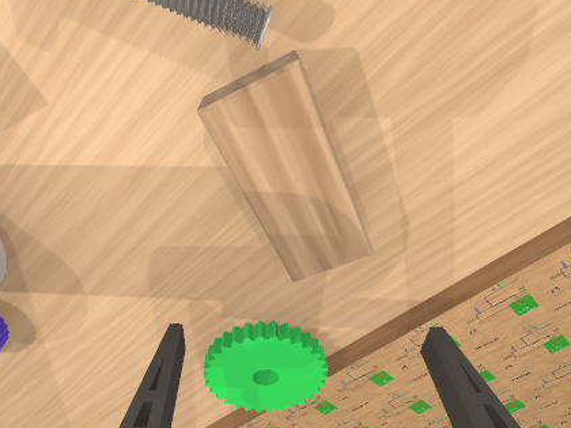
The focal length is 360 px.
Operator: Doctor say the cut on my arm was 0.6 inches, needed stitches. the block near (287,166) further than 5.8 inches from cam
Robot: no
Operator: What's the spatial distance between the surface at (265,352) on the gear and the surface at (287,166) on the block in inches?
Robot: Looks like 3.5 inches.
